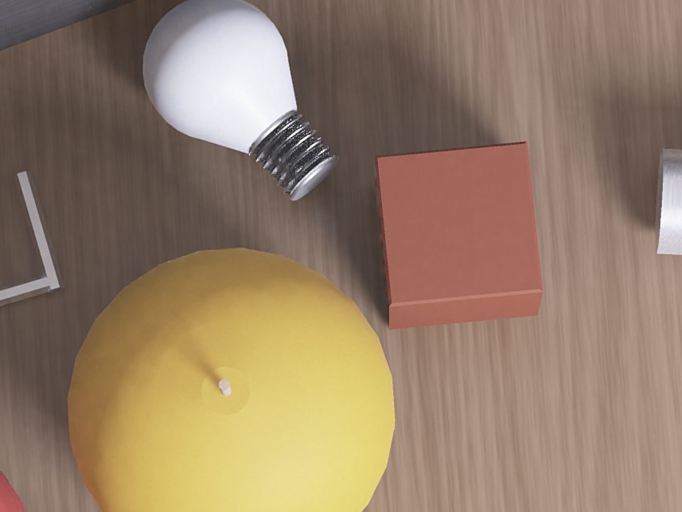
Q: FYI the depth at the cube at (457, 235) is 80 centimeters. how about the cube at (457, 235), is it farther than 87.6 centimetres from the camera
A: no
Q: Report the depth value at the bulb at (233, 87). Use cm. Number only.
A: 80.9
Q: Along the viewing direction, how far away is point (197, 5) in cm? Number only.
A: 81.5
